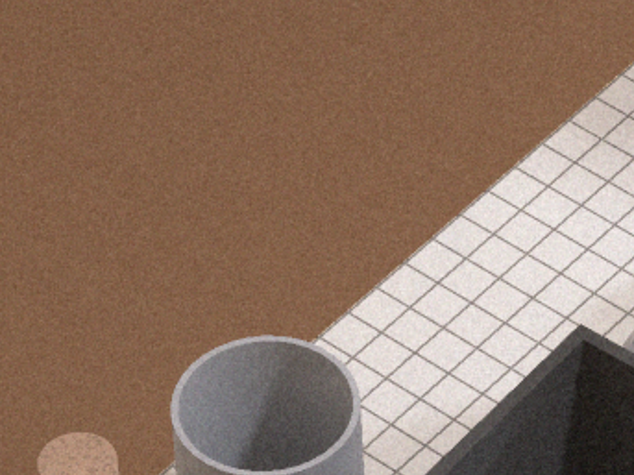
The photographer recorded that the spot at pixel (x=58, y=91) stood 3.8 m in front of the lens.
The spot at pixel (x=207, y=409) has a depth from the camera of 2.27 m.
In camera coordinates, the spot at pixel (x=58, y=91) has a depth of 3.8 m.
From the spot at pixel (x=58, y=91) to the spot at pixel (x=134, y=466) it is 0.38 m.
